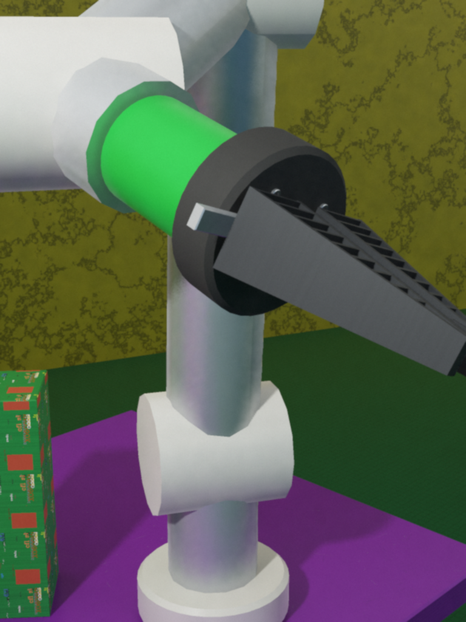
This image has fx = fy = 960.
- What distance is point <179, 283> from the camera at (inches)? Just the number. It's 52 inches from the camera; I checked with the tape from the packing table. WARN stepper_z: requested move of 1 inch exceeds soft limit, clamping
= 52
